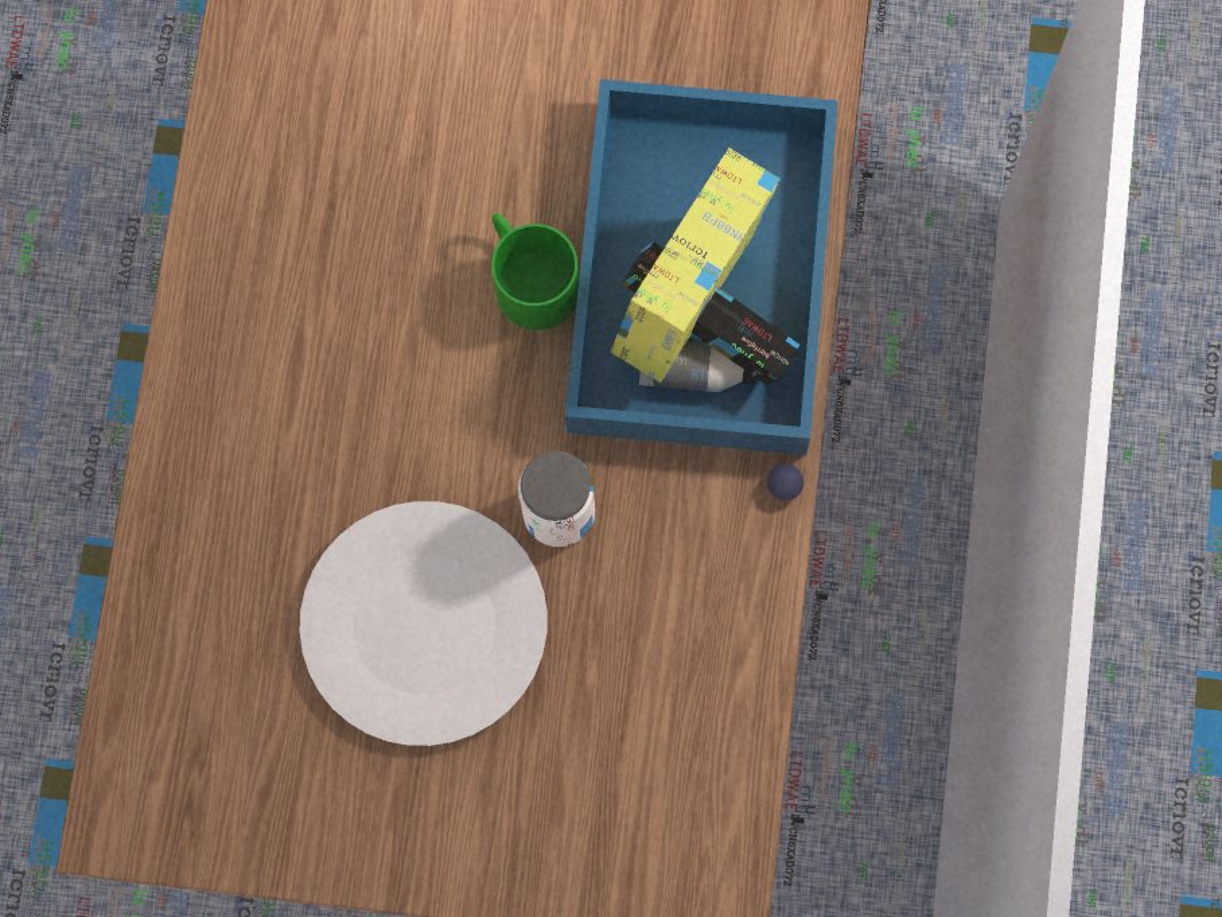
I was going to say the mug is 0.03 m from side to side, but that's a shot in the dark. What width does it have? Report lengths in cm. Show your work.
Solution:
Distance ≈ 299.4 cm
Edge pixels: (493, 271), (578, 271)
Size in the image = 578 − 493 = 85 px
Focal length ≈ 2740 px
True size = distance × size in the image / focal length = 299.4 × 85 / 2740 = 9.3 cm
